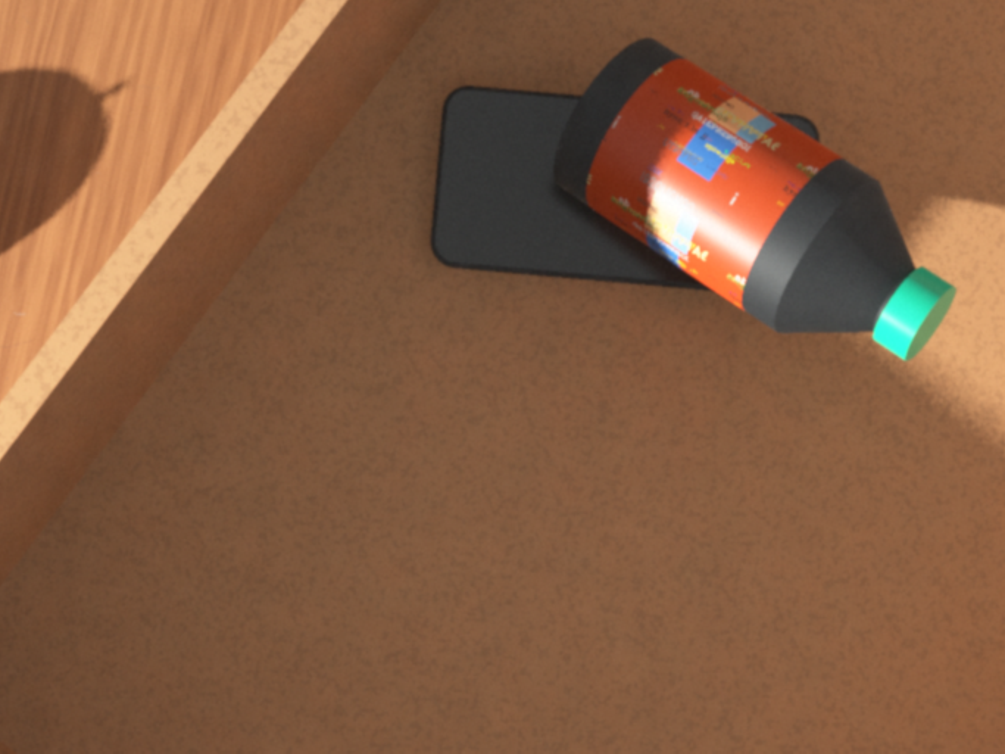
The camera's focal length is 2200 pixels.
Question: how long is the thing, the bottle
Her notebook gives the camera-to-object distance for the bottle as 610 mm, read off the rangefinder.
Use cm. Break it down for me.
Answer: Depth = 61.0 cm, as given
Endpoints: (584, 94), (936, 329)
Span in pixels = sqrt((936 - 584)^2 + (329 - 94)^2) = 423 px
Physical span = depth * span in pixels / focal length = 61.0 * 423 / 2200 = 11.7 cm
